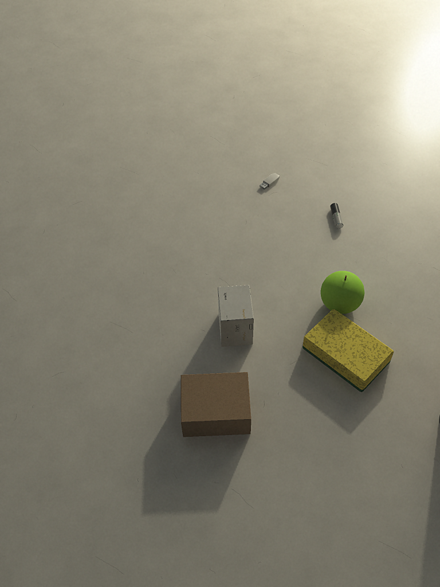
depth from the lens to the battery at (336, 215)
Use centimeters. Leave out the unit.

115.3

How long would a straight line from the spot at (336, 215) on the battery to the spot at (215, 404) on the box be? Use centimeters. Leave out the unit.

43.8

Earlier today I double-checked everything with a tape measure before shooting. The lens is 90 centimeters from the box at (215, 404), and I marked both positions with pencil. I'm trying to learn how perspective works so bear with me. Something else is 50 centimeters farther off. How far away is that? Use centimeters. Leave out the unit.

140

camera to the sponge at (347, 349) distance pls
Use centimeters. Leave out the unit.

96.8

